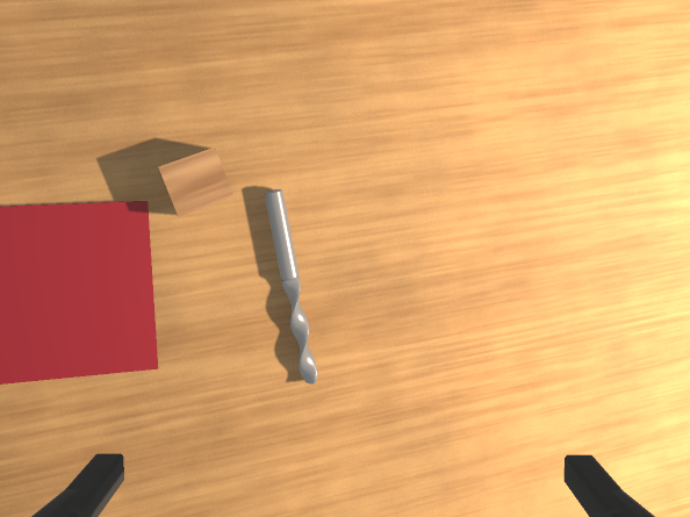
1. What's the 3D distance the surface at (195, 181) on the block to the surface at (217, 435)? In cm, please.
~13.1 cm
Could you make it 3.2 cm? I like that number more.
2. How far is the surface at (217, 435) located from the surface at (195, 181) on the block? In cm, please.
roughly 13.1 cm
